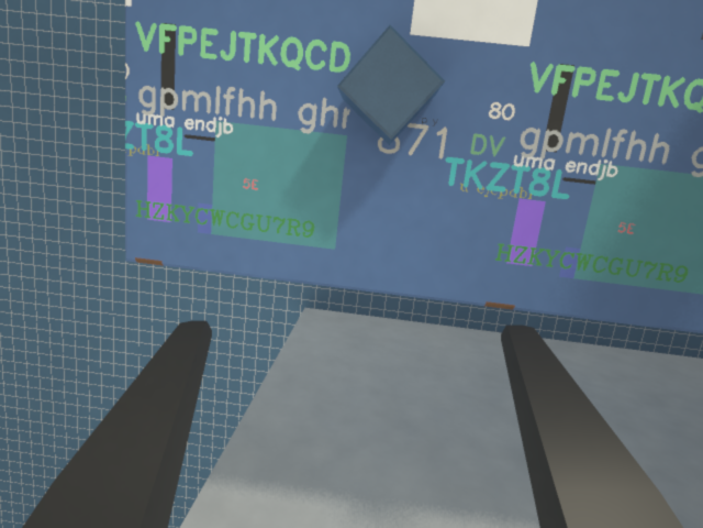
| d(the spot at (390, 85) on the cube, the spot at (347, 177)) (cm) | 5 |
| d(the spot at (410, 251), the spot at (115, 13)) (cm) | 109 |
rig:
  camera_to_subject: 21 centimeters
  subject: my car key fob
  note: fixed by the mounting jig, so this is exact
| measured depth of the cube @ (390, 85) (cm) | 17 |
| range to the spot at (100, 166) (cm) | 102 |
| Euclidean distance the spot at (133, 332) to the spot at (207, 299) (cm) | 23 |
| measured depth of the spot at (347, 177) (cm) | 21 |
